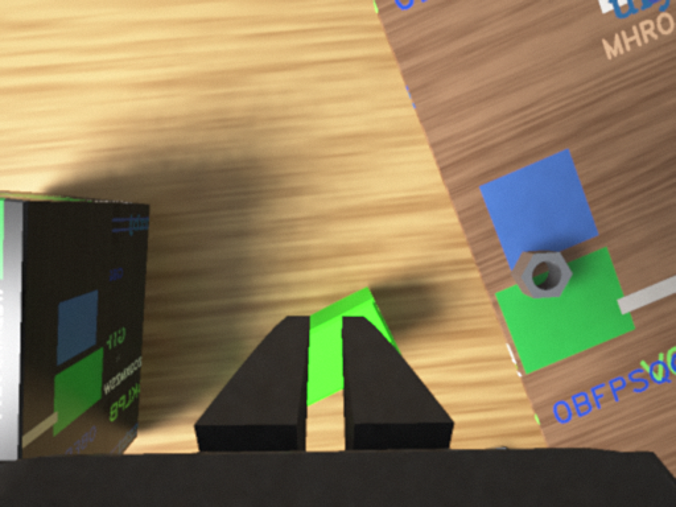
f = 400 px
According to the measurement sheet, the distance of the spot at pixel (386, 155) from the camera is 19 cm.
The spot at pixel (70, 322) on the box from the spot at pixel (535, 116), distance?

About 21.1 cm.

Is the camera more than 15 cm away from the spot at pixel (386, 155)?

Yep.

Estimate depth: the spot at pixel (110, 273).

About 16 cm.

